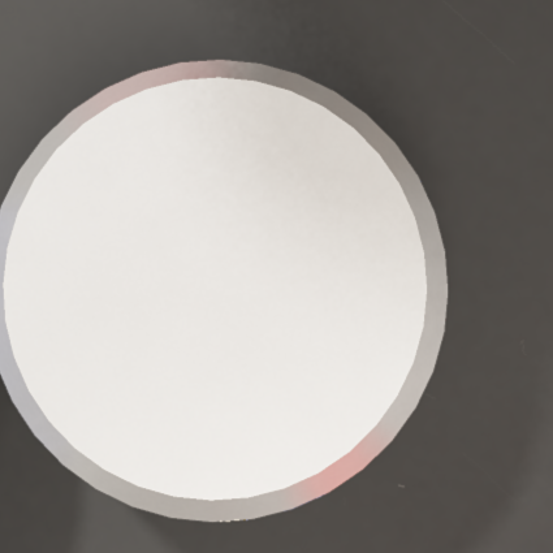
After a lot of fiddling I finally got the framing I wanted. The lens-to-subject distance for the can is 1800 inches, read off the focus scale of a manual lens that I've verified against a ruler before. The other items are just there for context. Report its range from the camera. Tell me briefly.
It looks closer to 15.1 inches, so I'd double-check that 1800 inches.
